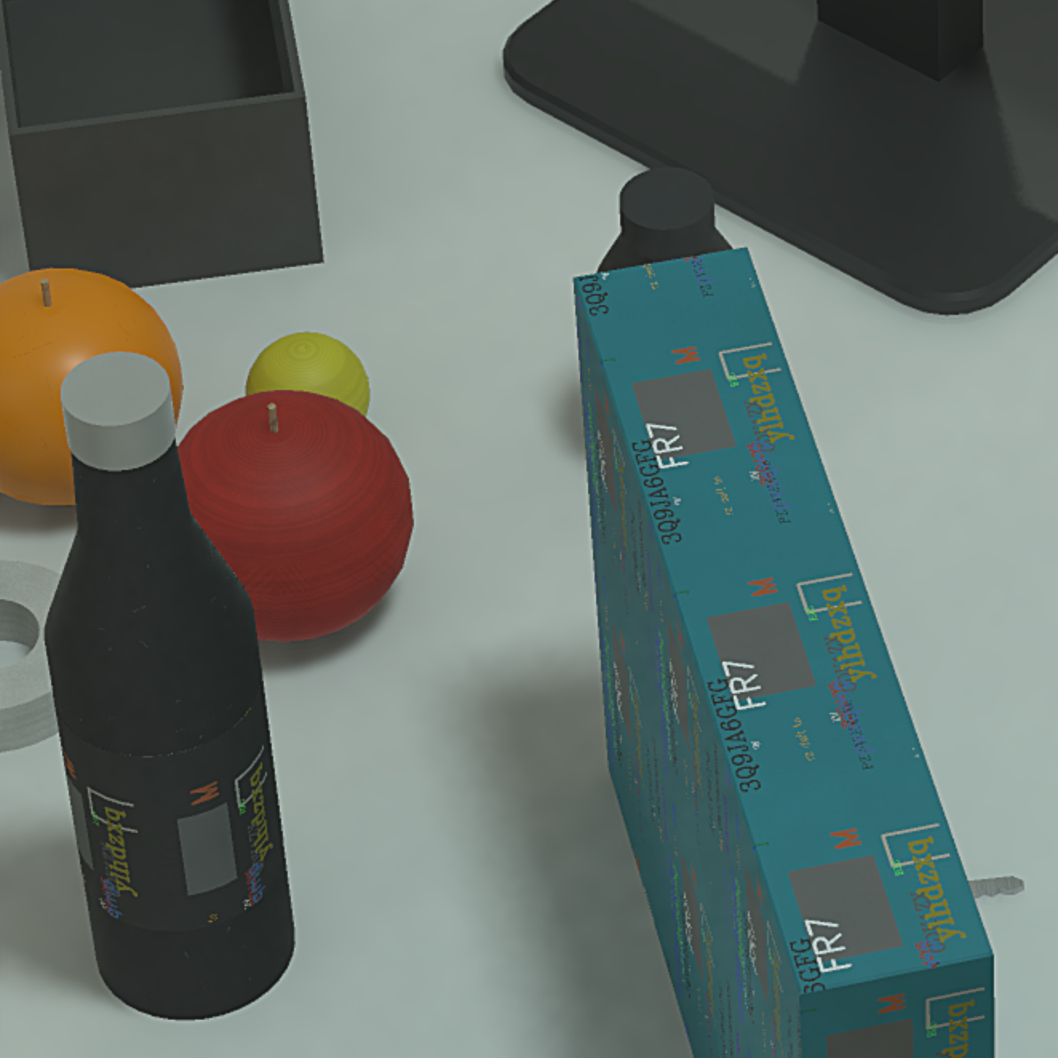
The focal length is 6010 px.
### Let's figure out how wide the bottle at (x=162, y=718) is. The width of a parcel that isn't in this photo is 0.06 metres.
0.06 metres

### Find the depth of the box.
1.61 metres

